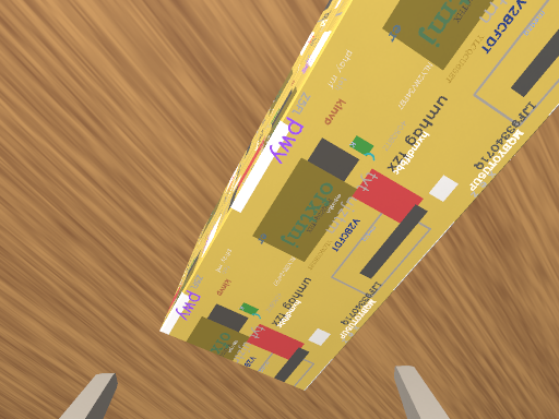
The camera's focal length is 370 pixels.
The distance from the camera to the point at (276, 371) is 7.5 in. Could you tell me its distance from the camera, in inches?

7.5 in

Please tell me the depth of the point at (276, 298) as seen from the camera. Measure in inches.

Roughly 6.7 in

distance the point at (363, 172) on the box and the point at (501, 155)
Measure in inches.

Roughly 2.1 in

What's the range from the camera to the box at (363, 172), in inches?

Roughly 5.6 in

